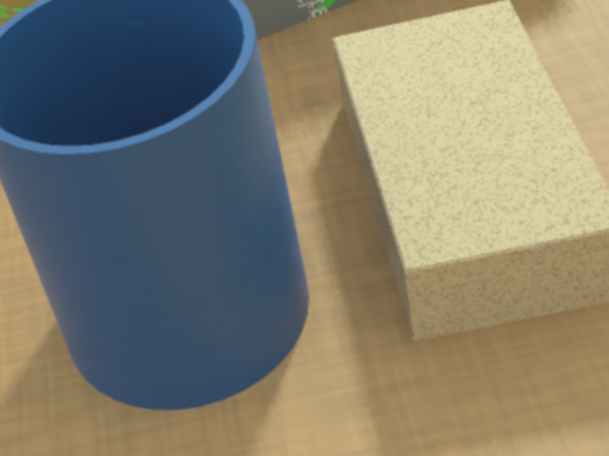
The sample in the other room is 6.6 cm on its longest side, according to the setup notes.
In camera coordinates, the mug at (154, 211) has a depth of 34.5 cm.
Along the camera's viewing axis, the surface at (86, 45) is 39.9 cm out.
